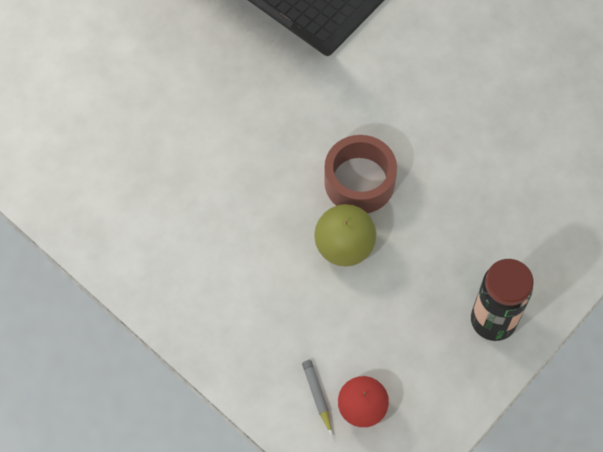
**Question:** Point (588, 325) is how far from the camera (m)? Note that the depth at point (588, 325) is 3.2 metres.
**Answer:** 3.2 metres, as you mentioned.

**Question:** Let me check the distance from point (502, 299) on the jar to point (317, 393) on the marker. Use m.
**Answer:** Straight line: 0.37 metres.

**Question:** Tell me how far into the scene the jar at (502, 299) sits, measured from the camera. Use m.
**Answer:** It's 1.9 metres away.

